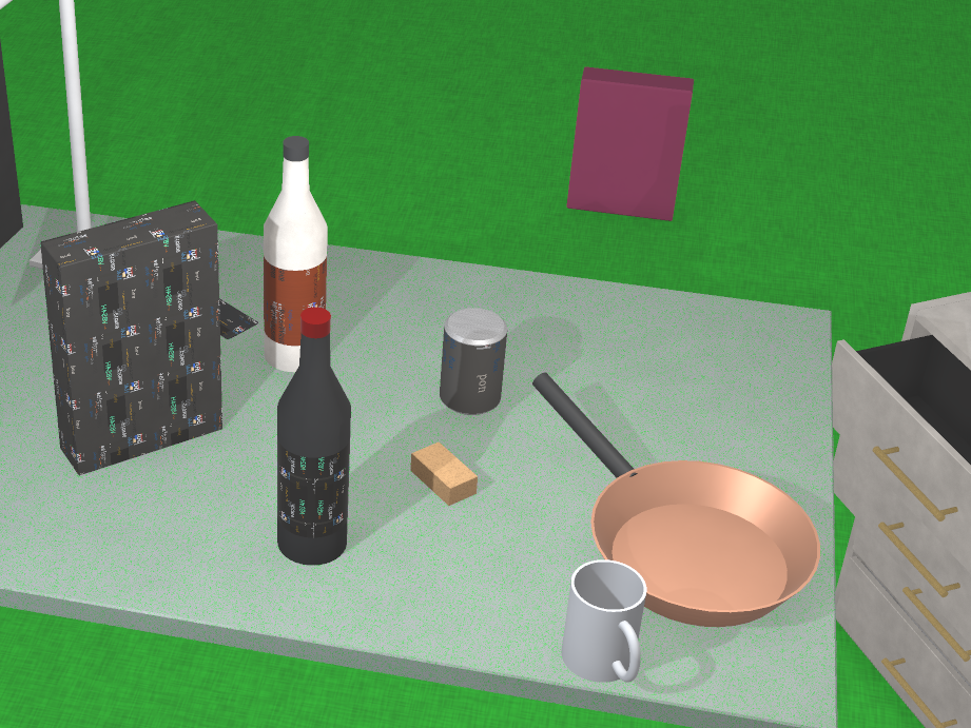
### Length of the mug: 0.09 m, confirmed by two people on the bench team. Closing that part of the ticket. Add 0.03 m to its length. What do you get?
0.12 m.

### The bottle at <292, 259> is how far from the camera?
1.56 m.

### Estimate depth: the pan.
1.46 m.

